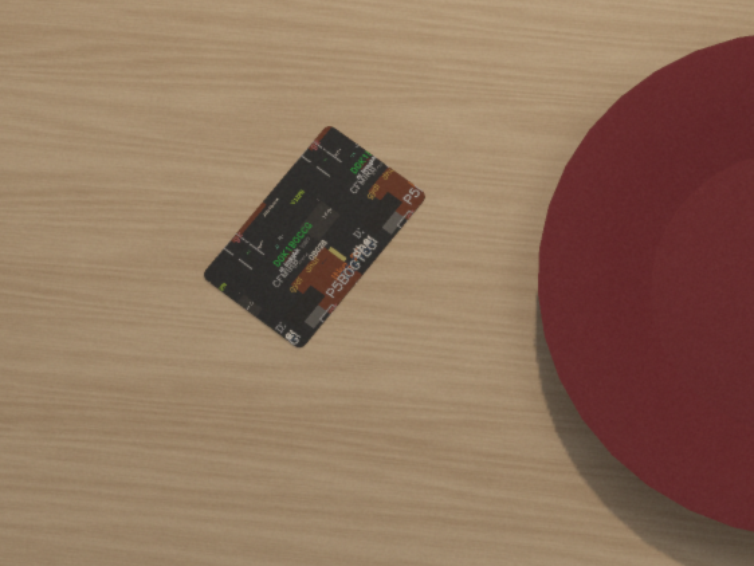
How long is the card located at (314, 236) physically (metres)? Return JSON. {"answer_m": 0.09}
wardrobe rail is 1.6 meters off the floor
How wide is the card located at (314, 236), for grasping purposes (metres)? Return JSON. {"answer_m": 0.05}
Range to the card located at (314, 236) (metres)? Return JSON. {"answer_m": 1.24}
